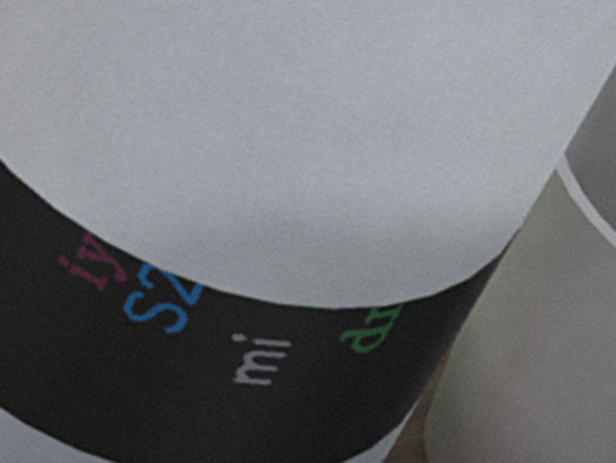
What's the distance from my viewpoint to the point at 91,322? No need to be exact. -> 34 centimeters
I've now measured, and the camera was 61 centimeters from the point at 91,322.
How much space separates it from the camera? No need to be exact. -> 61 centimeters
